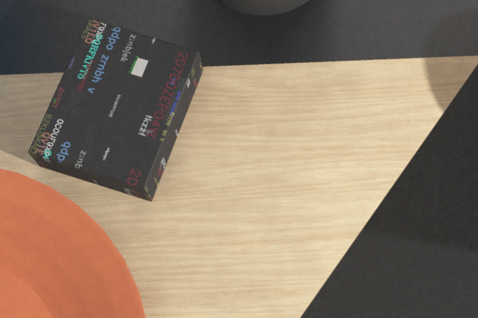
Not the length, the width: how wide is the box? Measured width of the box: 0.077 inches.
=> Roughly 2.8 inches. The 0.077 inches figure must have the wrong number or unit.
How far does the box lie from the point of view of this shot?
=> Its depth is about 19.8 inches.
